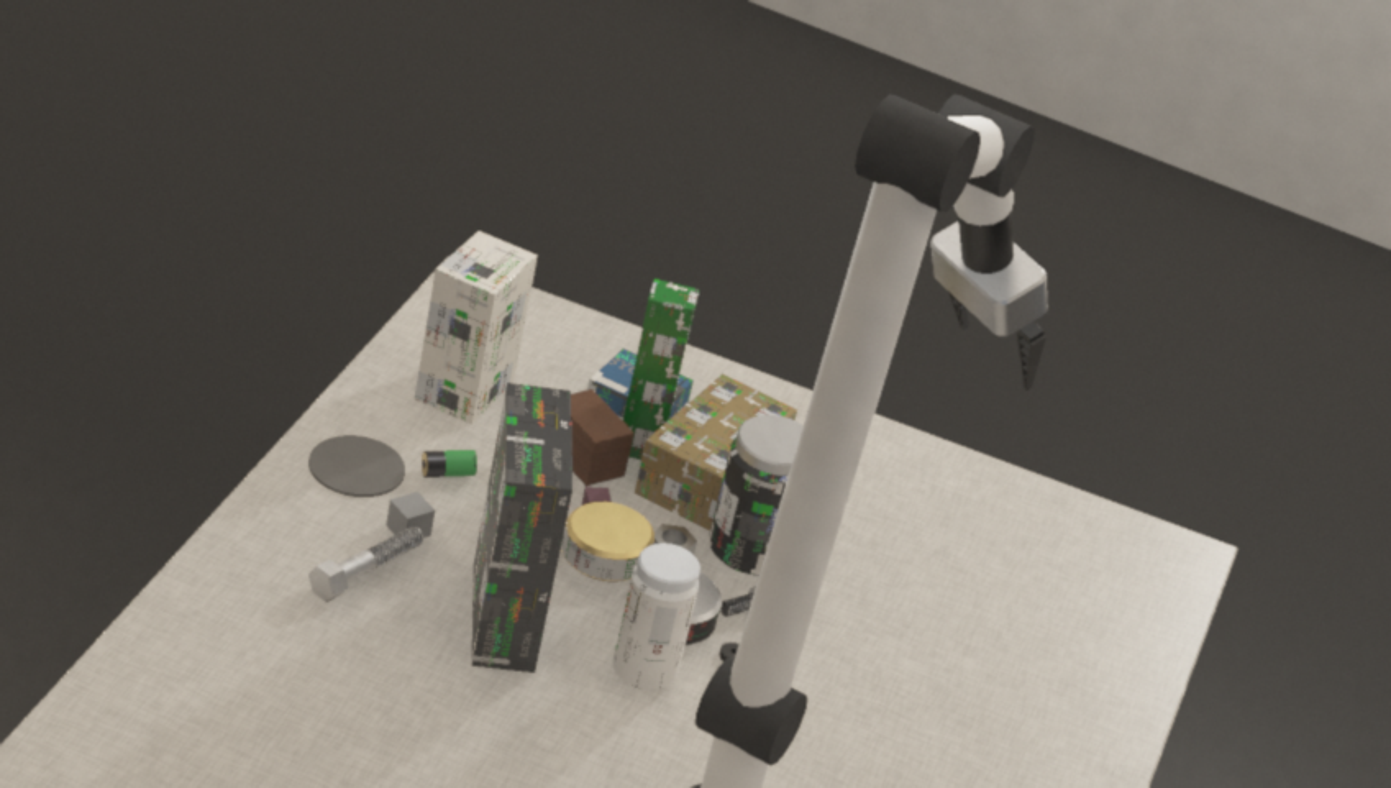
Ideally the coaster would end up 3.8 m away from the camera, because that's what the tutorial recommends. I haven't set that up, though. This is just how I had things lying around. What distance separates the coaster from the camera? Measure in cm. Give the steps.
Actual size: about 9.2 cm
Opposite edges: (309, 466), (404, 466)
Size in pixels = 404 - 309 = 95 px
Focal length: about 2970 px
Distance from the camera = focal length * actual size / size in pixels = 2970 * 9.2 / 95 = 287.6 cm
